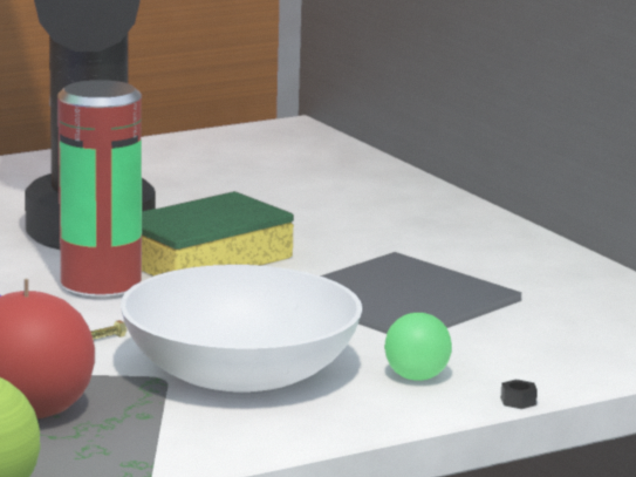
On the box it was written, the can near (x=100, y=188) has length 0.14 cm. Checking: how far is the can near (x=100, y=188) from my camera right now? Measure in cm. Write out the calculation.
0.14 cm can't be right, so I'll go by the picture.
Physical size ~ 14.0 cm
Opposite edges: (99, 80), (99, 299)
Size in the image = 299 - 80 = 219 px
Focal length ~ 2180 px
Distance from the camera = focal length * physical size / size in the image = 2180 * 14.0 / 219 = 139.4 cm
